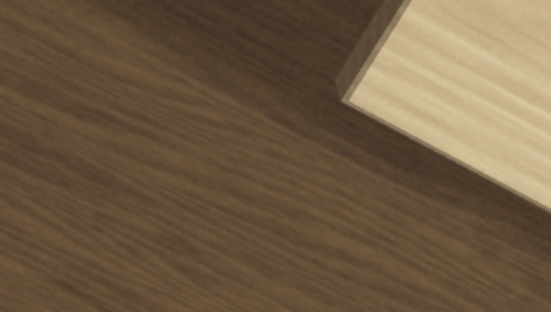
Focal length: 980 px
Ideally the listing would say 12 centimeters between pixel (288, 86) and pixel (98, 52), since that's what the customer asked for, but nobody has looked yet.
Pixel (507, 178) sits 38.1 centimeters from the camera.
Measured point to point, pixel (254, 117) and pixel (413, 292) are 33.1 centimeters apart.
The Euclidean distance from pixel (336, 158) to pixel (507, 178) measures 86.3 centimeters.
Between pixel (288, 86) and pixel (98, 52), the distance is 23.5 centimeters.
